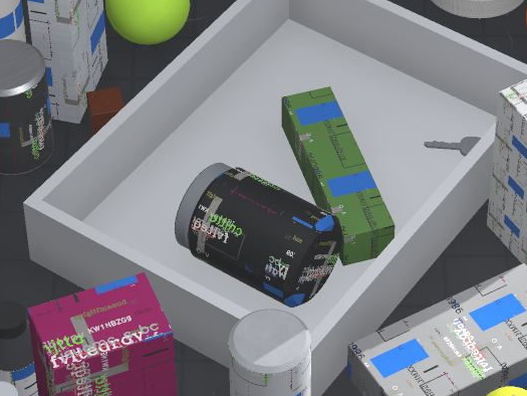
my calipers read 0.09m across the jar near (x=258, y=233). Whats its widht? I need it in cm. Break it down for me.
Physical size = 9.0 cm (as stated)
So the width is 9.0 cm.
